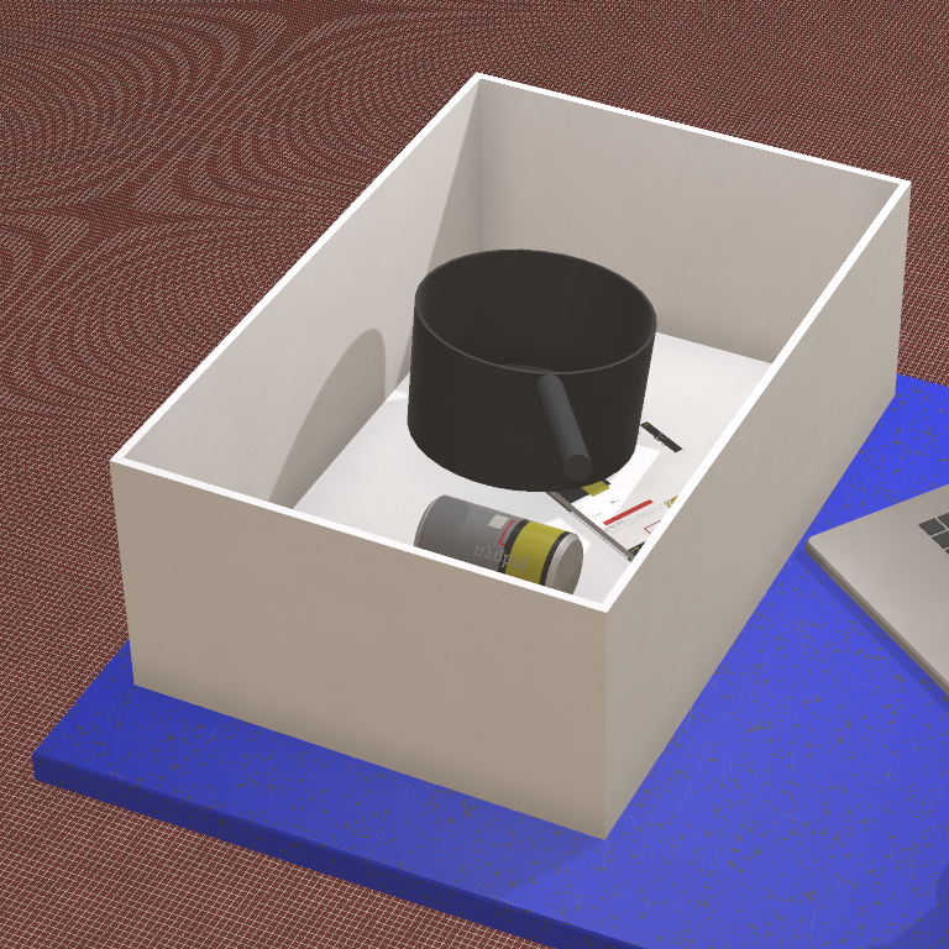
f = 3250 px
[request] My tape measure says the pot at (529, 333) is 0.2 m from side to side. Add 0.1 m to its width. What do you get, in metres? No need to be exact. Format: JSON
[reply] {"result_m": 0.3}
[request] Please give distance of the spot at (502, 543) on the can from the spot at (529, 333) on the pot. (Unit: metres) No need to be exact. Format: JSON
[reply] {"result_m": 0.3}
